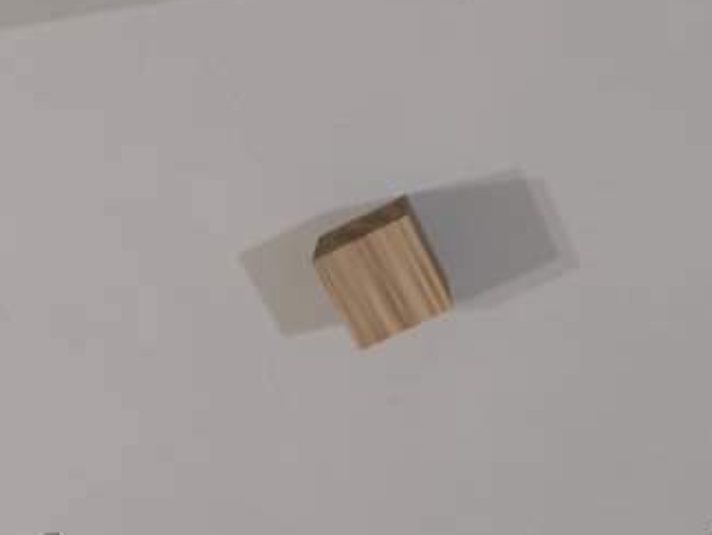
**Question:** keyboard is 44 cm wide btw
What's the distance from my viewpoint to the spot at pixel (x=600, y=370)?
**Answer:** Close to 37.4 cm.

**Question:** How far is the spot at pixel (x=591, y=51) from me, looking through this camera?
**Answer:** Around 34.3 cm.

